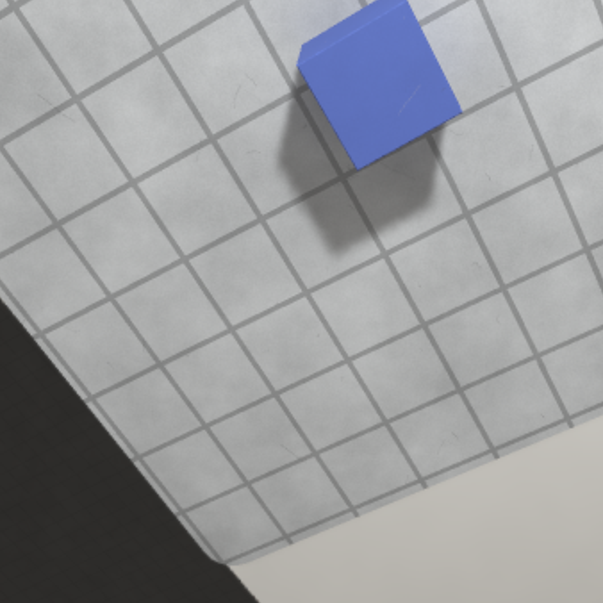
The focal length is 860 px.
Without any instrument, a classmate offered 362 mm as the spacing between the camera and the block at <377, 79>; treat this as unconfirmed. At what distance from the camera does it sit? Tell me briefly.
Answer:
The block at <377, 79> has a depth from the camera of 316 mm.
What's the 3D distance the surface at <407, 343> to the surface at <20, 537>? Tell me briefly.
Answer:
Straight-line distance, the surface at <407, 343> to the surface at <20, 537>: 1440 mm.
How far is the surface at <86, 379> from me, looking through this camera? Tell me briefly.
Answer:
The range from the camera to the surface at <86, 379> is 430 mm.
